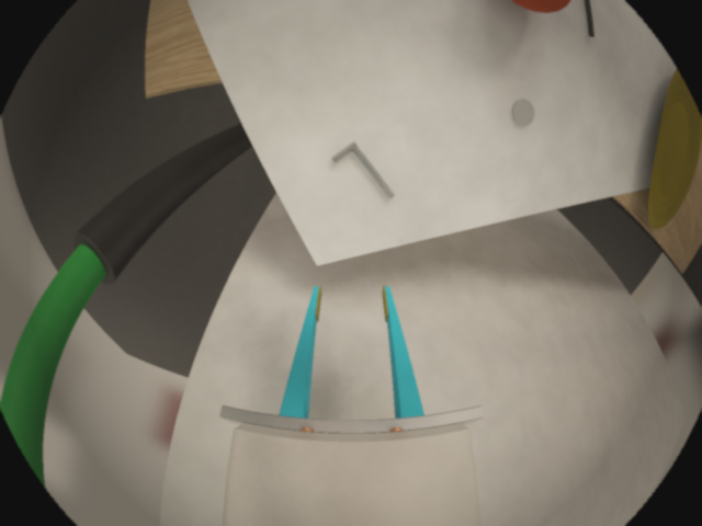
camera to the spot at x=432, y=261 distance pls Approx. 45.4 cm
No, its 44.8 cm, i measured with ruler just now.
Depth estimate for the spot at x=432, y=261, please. 44.8 cm
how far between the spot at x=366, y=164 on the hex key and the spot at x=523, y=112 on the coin Approx. 11.4 cm
